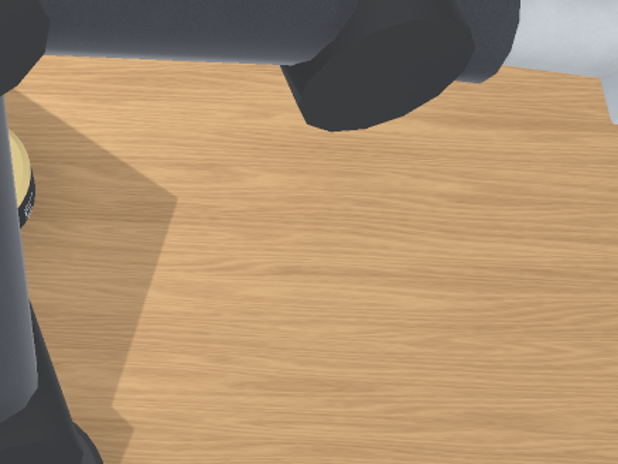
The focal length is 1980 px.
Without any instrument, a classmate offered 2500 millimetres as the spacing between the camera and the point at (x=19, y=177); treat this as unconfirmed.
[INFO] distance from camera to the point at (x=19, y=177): 1213 millimetres
